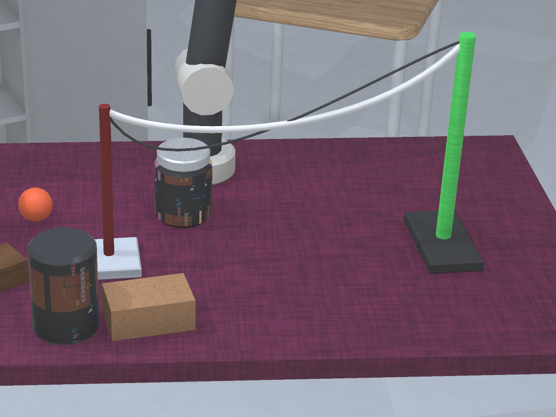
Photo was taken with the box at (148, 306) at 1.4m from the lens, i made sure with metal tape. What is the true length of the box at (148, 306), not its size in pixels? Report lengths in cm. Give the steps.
Depth = 140.0 cm (as stated)
Opposite edges: (103, 312), (195, 300)
Span in the image = √((195 - 103)² + (312 - 300)²) = 93 px
Focal length ≈ 1310 px
Real span = depth × span in the image / focal length = 140.0 × 93 / 1310 = 9.9 cm
